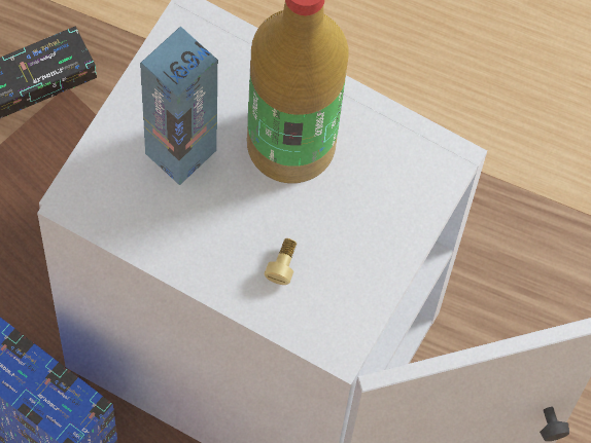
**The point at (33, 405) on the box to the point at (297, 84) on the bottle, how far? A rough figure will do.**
About 0.5 m.

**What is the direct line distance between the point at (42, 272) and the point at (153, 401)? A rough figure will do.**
Close to 0.2 m.

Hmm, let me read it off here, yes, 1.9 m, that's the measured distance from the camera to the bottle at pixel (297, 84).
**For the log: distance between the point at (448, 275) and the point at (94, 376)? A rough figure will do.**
It comes to 0.4 m.

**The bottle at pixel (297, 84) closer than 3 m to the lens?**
yes

